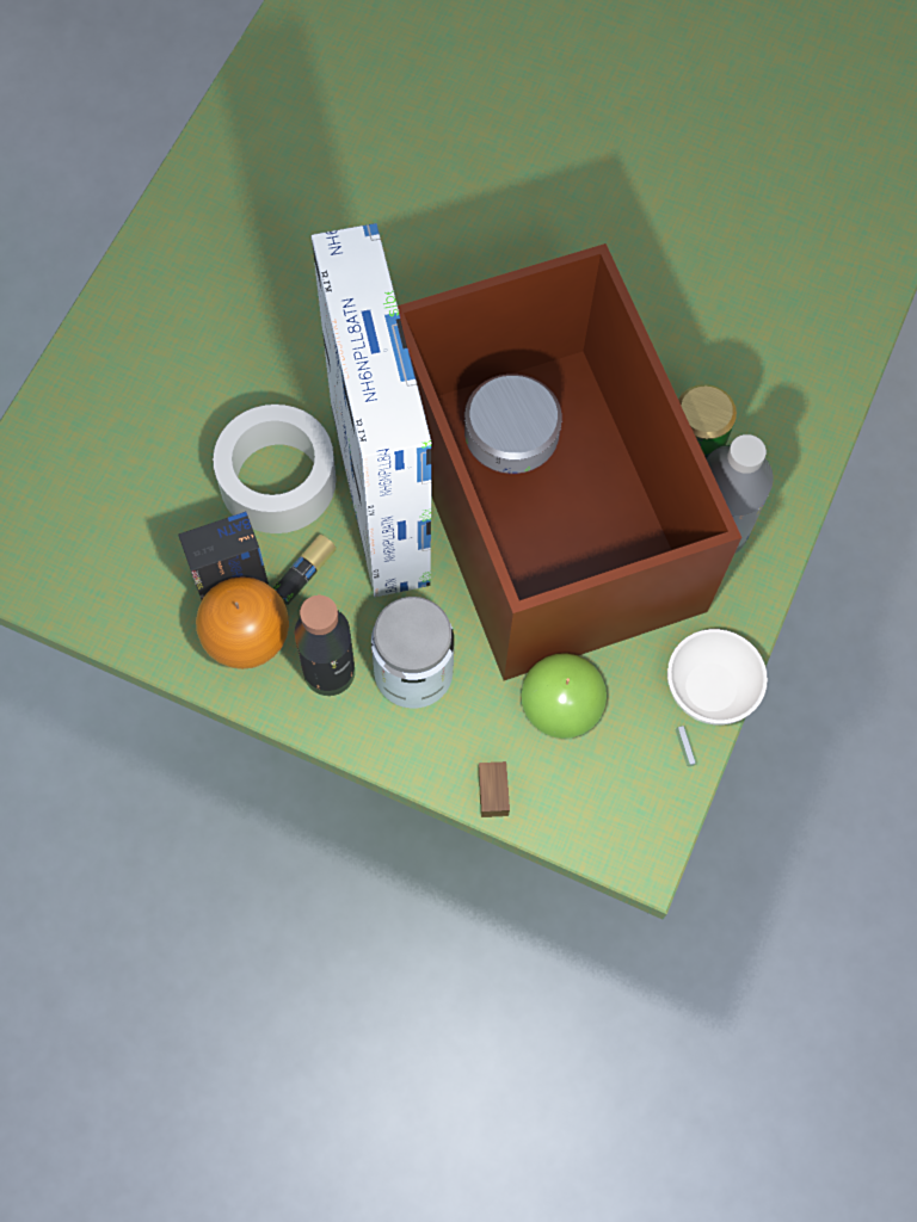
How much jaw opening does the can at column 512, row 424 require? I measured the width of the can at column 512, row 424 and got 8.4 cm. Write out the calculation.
Real span = 8.4 cm (your figure)
So the width is 8.4 cm.
